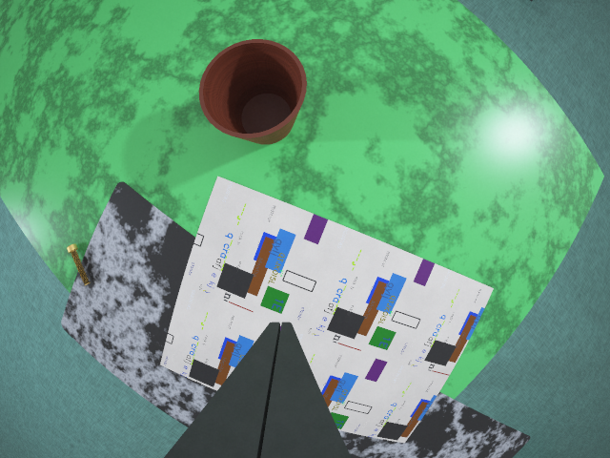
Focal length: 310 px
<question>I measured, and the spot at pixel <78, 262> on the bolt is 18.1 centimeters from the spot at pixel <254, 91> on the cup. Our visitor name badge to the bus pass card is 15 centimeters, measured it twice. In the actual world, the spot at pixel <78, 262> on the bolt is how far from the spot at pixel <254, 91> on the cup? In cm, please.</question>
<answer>18.1 centimeters</answer>
